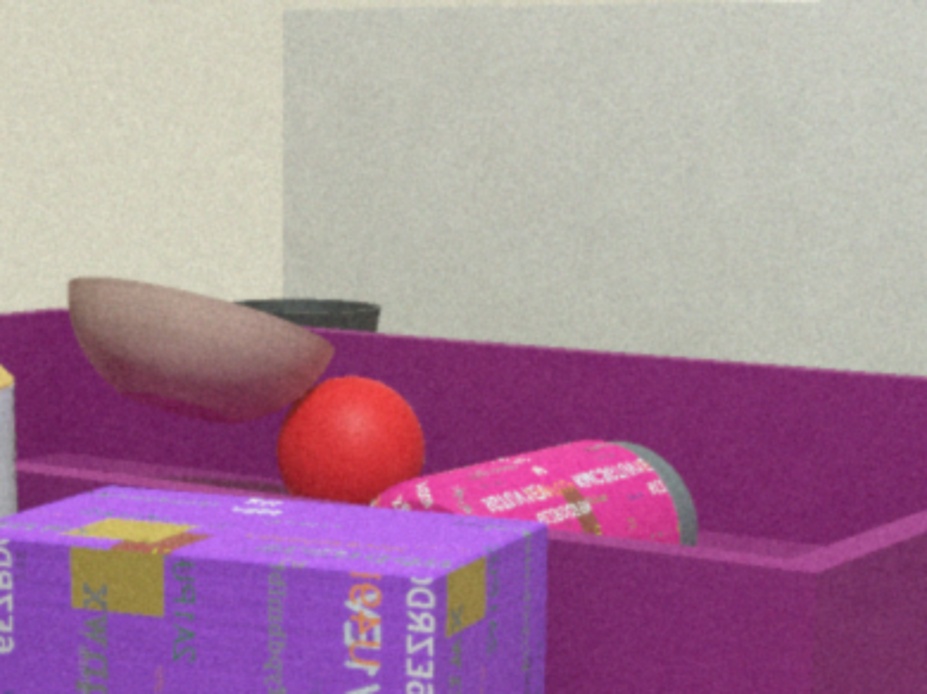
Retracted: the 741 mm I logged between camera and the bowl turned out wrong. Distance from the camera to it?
Estimated at 971 mm.

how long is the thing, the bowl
About 102 mm, I think.

